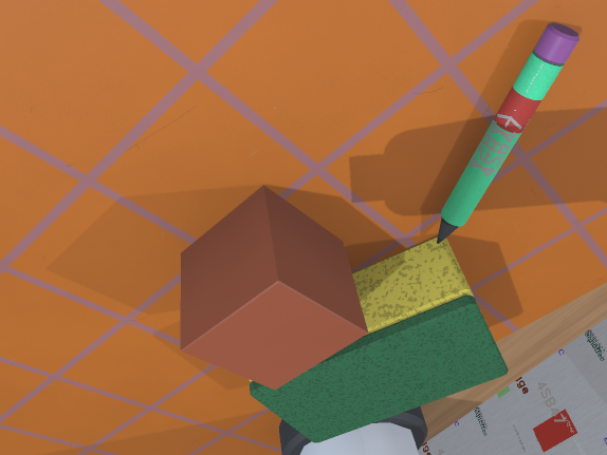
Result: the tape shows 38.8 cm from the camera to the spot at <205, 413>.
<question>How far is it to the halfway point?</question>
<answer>19.4 cm.</answer>
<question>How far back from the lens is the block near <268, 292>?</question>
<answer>21.3 cm.</answer>
